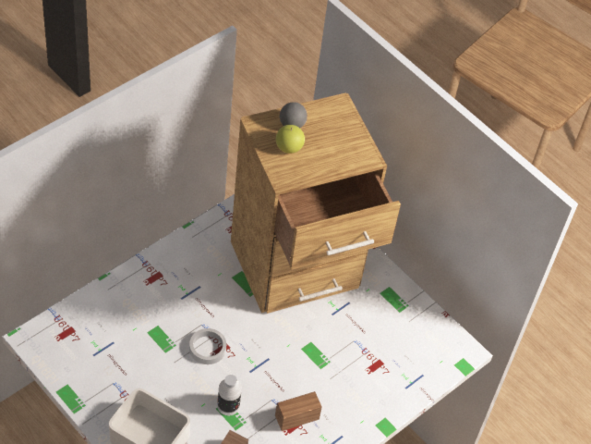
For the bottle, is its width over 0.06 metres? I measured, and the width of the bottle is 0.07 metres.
Yes.
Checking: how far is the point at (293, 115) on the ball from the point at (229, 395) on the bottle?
Around 0.9 metres.
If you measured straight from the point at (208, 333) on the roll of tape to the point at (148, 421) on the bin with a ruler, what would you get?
Around 0.38 metres.
